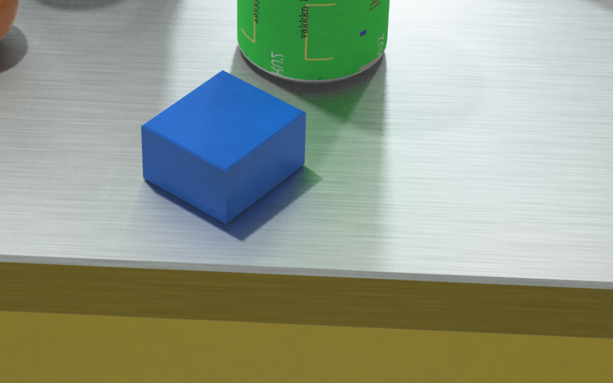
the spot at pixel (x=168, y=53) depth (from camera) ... 85.2 cm
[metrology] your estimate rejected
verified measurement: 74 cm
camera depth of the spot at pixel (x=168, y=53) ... 74 cm
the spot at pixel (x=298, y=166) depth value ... 68.7 cm
